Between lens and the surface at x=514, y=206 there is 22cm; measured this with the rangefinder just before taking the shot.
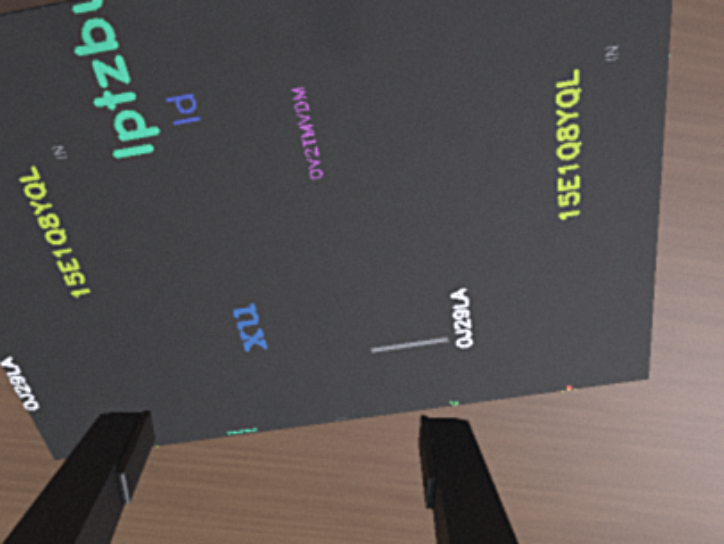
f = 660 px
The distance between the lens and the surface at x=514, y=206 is 22cm.
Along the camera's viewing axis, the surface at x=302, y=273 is 23.1cm out.
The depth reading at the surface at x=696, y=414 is 28.8cm.
